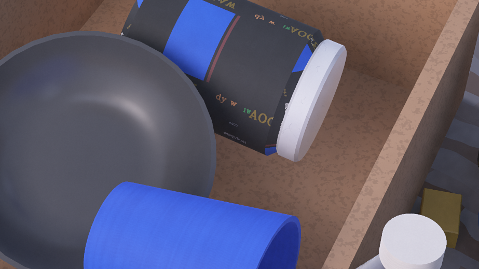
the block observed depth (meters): 0.82
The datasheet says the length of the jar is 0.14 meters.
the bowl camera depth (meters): 0.75
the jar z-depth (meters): 0.75
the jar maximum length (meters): 0.14
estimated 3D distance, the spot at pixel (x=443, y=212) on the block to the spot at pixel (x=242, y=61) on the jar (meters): 0.18
